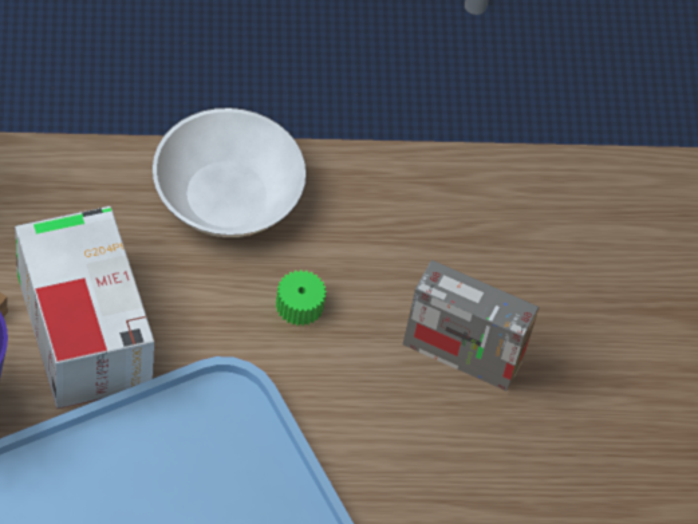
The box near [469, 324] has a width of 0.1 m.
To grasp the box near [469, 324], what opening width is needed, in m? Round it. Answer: 0.1 m
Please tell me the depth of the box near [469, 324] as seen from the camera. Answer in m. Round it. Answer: 2 m
